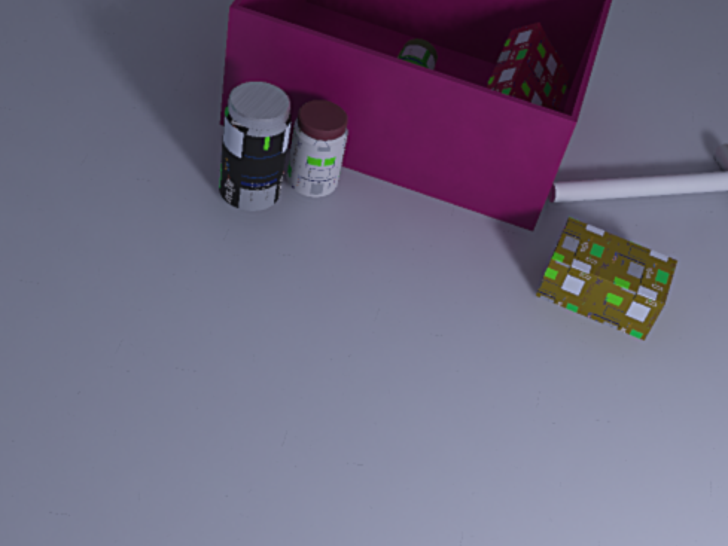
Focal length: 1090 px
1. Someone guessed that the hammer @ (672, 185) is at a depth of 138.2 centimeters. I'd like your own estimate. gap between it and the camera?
Close to 136 centimeters.
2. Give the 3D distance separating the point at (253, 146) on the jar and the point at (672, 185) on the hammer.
Roughly 54.1 centimeters.
